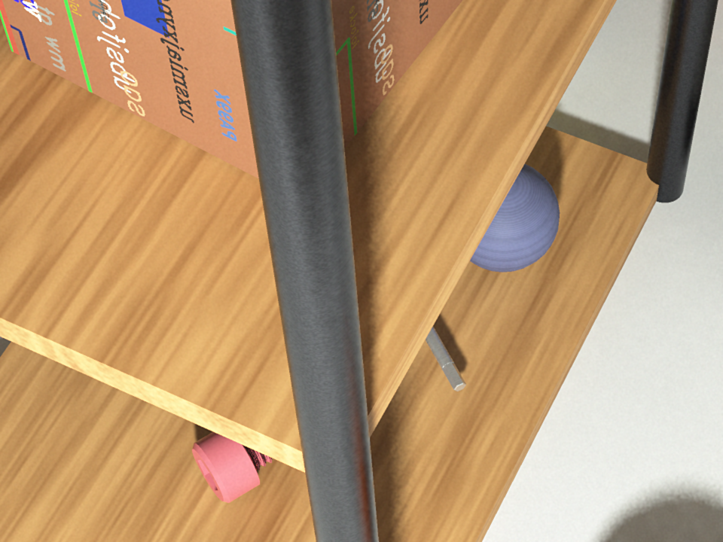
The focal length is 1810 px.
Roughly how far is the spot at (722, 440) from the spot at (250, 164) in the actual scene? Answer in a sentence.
The 3D distance between the spot at (722, 440) and the spot at (250, 164) comes to 272 mm.
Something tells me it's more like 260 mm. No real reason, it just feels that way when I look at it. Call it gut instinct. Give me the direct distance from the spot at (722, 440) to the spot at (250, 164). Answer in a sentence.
Taking depth into account, the spot at (722, 440) and the spot at (250, 164) are 272 mm apart.
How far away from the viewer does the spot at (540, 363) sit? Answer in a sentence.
The distance between the lens and the spot at (540, 363) is 678 mm.
